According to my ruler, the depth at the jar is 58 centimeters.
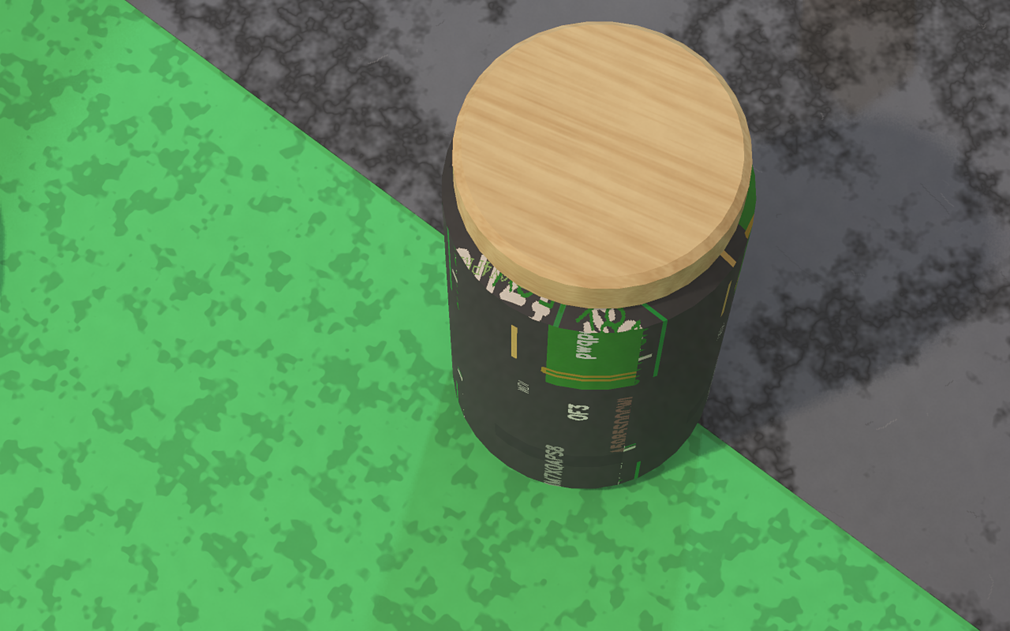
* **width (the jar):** 9 centimeters
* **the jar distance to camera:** 58 centimeters
